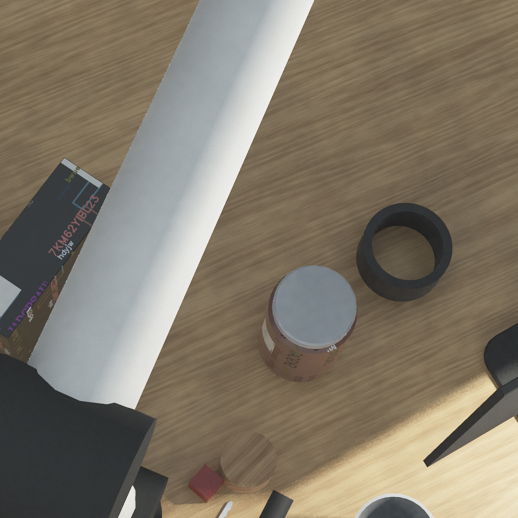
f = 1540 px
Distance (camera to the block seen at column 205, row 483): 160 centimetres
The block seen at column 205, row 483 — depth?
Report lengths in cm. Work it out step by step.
Depth ≈ 160.0 cm, as given
Answer: 160.0 cm
